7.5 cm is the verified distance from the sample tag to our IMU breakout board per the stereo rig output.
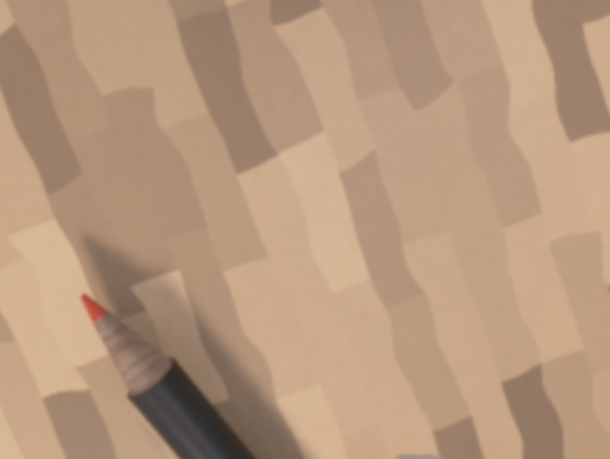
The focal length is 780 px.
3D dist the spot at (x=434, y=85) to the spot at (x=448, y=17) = 1.7 cm
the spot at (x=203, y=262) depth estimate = 21.1 cm
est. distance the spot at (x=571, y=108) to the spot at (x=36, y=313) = 15.5 cm
